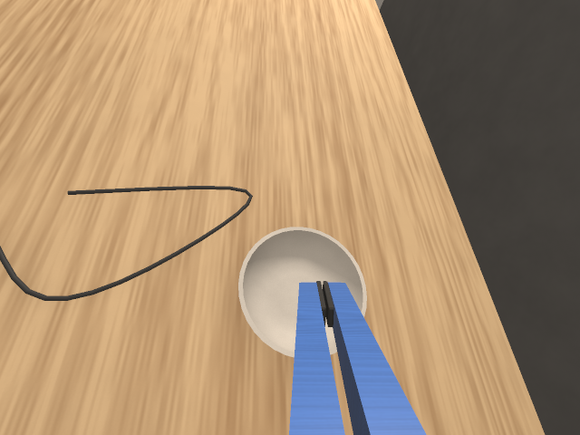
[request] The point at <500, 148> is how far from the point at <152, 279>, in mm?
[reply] 499
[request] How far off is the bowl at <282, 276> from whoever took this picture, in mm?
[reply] 218
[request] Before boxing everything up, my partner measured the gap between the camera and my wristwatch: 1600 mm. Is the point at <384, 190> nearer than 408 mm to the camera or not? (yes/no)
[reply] yes
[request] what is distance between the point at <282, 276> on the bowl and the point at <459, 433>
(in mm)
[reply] 164
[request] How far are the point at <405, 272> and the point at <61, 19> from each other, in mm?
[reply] 460
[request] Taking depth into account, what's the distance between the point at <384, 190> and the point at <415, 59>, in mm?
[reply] 532
